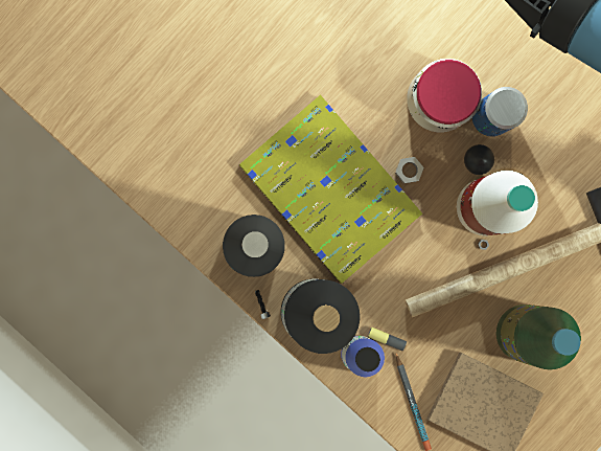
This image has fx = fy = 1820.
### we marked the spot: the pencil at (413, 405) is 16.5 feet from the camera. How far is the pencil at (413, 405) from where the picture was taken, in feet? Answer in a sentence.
The camera depth at the pencil at (413, 405) is 16.5 feet.

